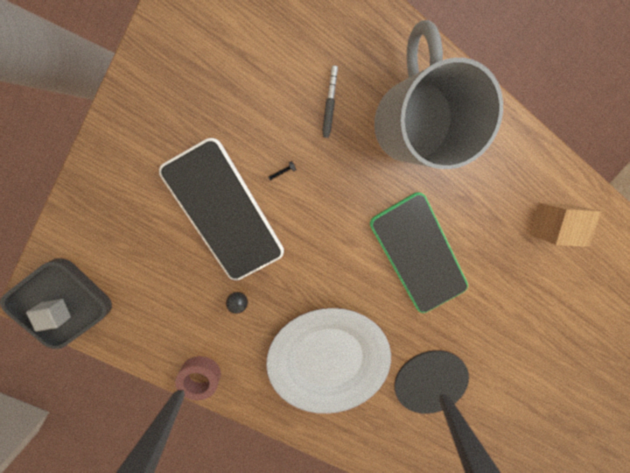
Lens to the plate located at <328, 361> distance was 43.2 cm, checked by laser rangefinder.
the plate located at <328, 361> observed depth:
43.2 cm
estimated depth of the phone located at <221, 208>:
35.7 cm
